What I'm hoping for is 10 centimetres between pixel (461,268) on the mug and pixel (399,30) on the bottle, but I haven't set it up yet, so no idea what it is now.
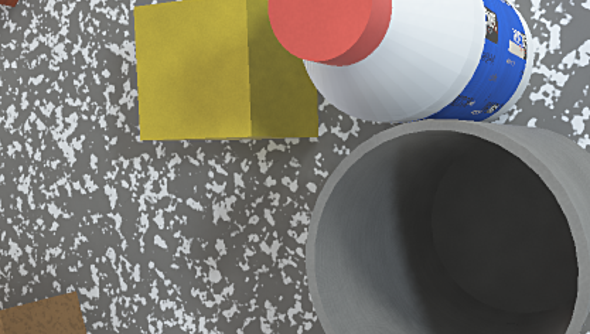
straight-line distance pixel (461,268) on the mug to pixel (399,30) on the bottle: 14 centimetres
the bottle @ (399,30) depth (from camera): 18 centimetres
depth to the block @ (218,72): 29 centimetres
